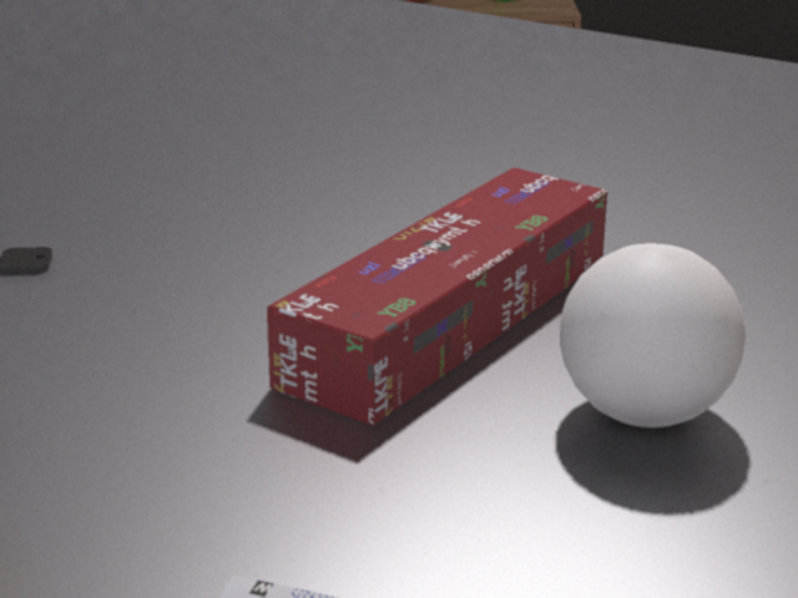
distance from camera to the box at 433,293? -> 57.8 cm
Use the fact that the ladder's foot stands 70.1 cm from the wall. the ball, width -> 6.5 cm
